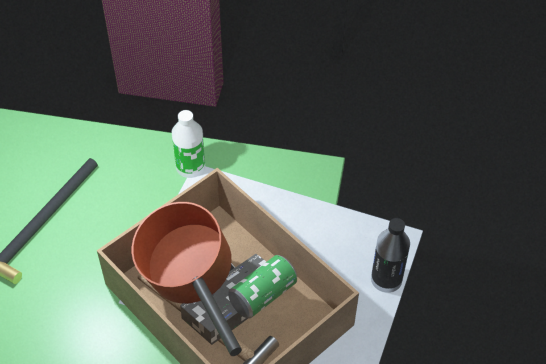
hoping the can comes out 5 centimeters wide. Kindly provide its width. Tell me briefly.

Around 6 centimeters across.

